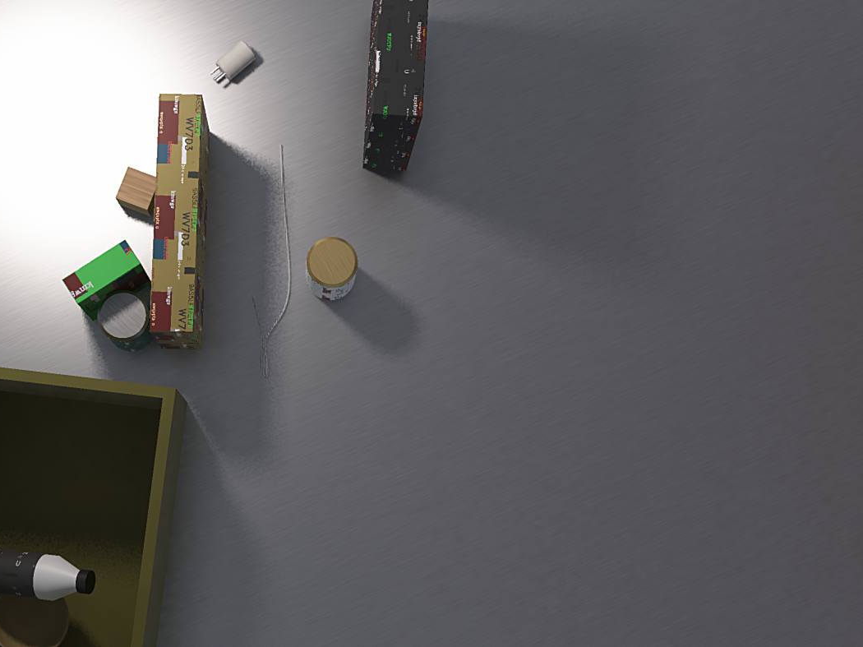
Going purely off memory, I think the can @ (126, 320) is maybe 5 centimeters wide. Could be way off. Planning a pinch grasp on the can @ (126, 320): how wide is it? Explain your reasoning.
Distance from the camera ~ 214.9 cm
Endpoints: (99, 324), (149, 318)
Size in the image = sqrt((149 - 99)**2 + (324 - 318)**2) = 50 px
Focal length ~ 1690 px
Actual size = distance from the camera * size in the image / focal length = 214.9 * 50 / 1690 = 6.4 cm
